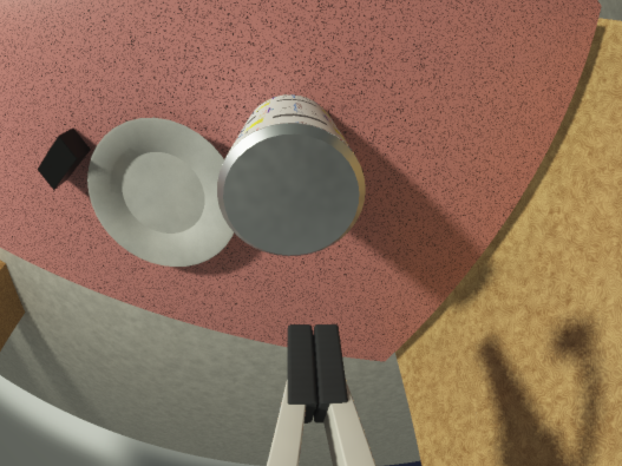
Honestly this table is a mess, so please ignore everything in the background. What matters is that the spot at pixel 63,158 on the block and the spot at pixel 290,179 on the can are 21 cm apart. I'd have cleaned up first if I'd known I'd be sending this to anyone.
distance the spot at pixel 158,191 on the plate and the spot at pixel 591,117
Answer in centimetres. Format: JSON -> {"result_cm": 45}
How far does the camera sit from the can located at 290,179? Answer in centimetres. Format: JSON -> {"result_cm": 12.4}
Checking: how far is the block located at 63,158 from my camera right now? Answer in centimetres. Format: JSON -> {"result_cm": 17.8}
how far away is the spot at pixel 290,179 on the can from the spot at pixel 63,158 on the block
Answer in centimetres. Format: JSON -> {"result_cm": 21}
